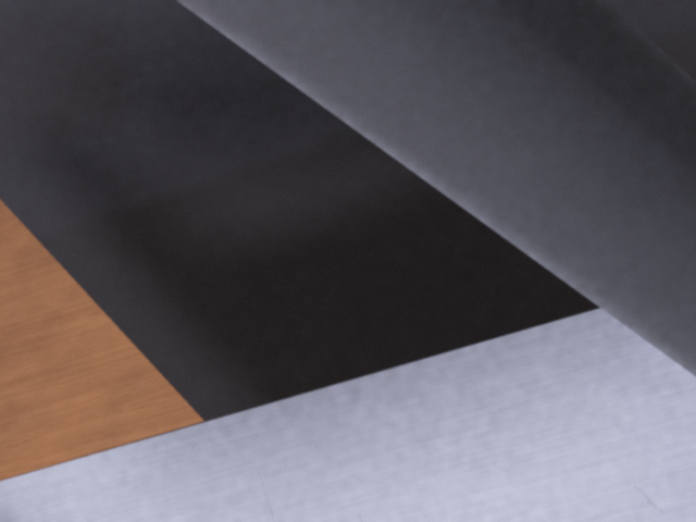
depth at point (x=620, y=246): 479 mm
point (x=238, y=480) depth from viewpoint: 880 mm
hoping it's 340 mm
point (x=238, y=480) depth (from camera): 880 mm
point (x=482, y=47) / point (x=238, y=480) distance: 484 mm
